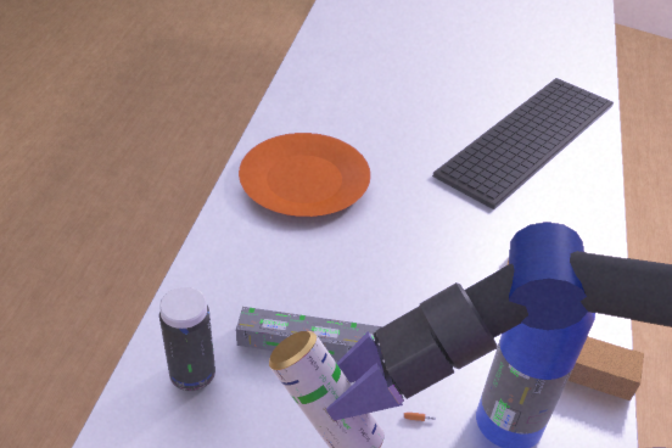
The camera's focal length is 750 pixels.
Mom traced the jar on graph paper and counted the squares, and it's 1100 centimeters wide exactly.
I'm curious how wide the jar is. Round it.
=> Roughly 6 centimeters. The 1100 centimeters figure must have the wrong number or unit.
